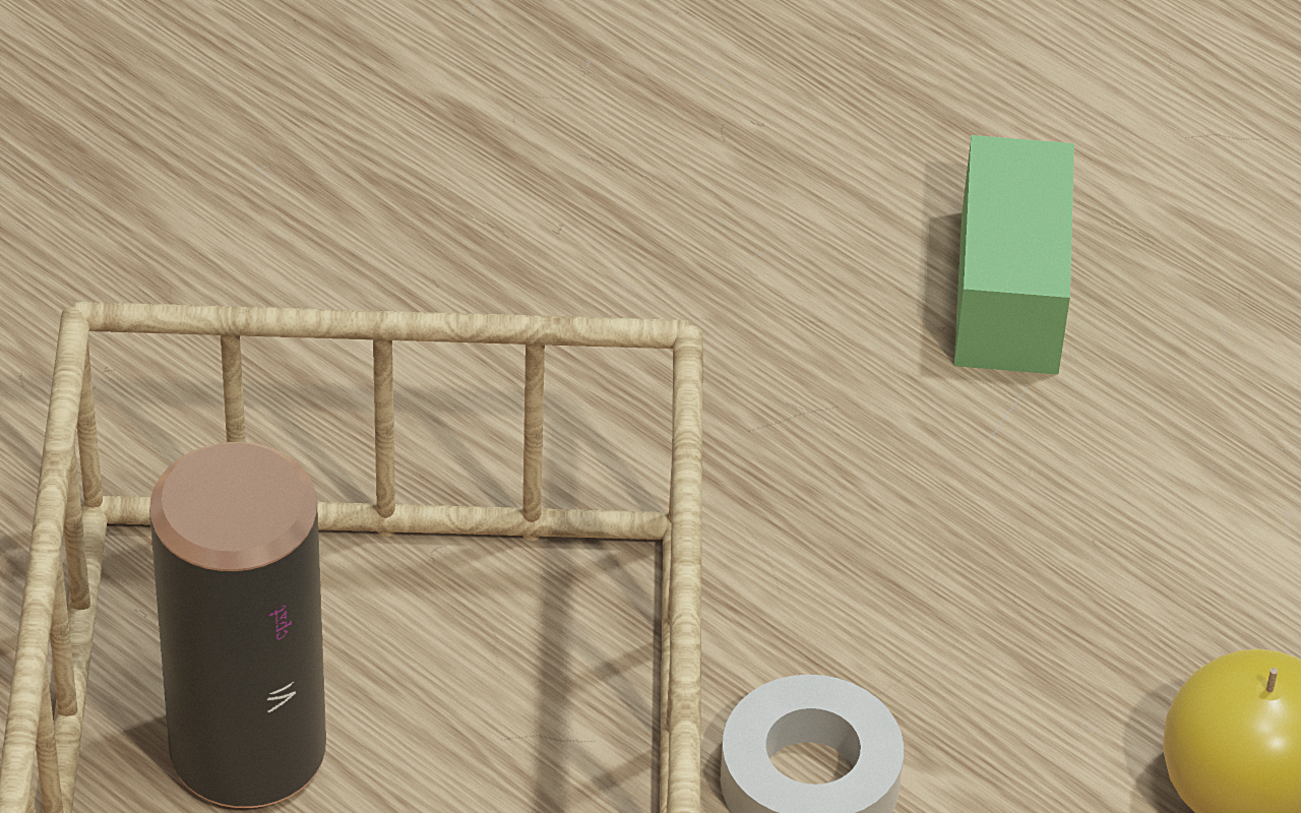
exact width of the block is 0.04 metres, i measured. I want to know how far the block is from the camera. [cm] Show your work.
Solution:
Actual span = 4.0 cm (given)
Edge pixels: (959, 252), (1070, 257)
Apparent span = √((1070 − 959)² + (257 − 252)²) = 111 px
Focal length ≈ 4460 px
Depth = focal length × actual span / apparent span = 4460 × 4.0 / 111 = 160.7 cm
